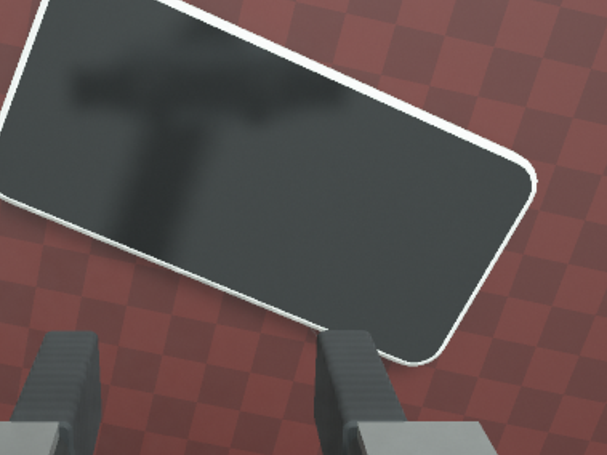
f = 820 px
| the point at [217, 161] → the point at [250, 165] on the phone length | 0.9 centimeters |
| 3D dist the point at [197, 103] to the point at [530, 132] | 9.5 centimeters |
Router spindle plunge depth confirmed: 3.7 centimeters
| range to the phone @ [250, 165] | 22.6 centimeters |
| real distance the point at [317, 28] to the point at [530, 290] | 10.3 centimeters |
